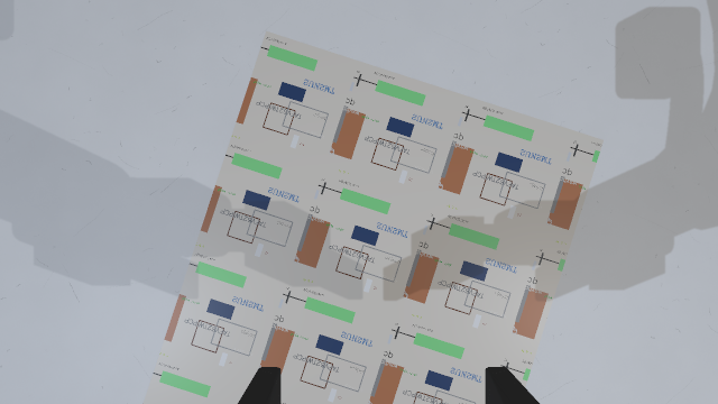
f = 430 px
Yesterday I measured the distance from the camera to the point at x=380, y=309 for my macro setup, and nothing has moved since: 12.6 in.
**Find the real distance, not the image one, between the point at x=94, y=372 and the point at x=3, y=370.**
2.7 in

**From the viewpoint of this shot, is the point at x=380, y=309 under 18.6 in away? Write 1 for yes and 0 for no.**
1

